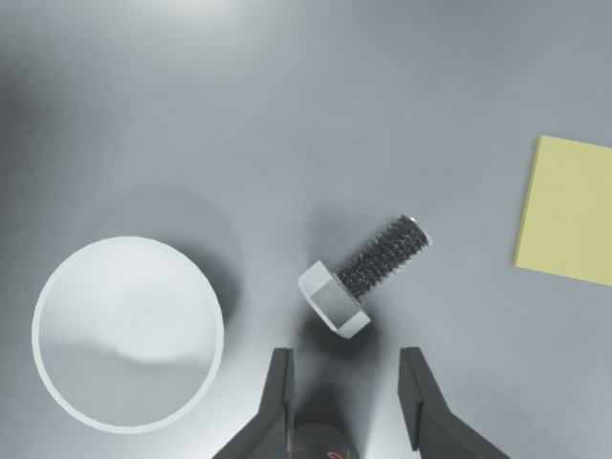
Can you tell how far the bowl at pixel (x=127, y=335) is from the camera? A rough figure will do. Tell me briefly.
21 cm, roughly.

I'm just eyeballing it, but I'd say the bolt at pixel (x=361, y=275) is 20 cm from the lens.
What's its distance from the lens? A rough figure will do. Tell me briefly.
Maybe 19 cm.

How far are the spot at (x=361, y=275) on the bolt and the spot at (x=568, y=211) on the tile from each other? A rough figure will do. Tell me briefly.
roughly 11 cm

